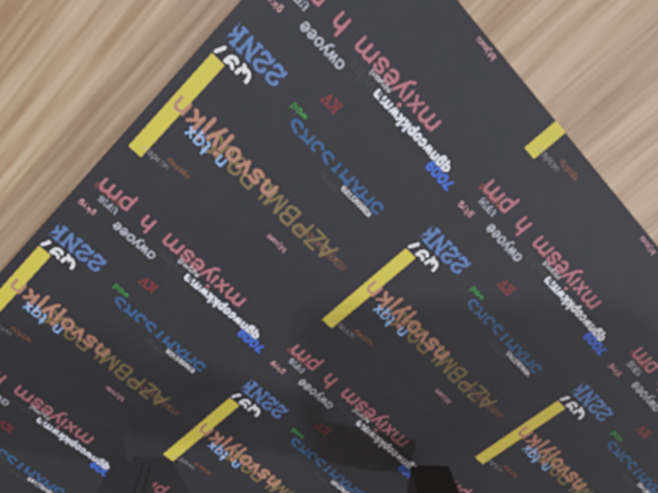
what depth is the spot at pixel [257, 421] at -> 13 cm
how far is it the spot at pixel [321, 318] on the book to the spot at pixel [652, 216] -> 7.3 cm
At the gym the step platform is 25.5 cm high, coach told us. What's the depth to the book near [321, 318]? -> 12 cm
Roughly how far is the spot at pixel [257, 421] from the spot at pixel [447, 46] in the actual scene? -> 8.7 cm
